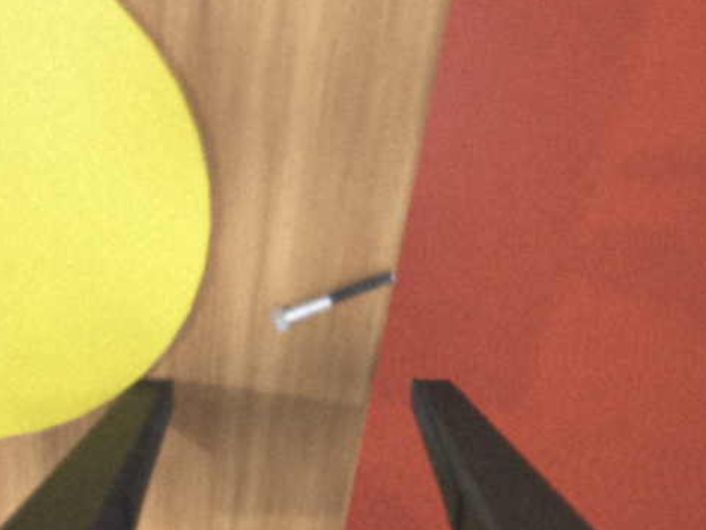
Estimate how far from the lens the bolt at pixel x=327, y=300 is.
11.6 cm
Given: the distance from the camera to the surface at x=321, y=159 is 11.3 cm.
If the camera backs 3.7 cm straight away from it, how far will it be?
15 cm
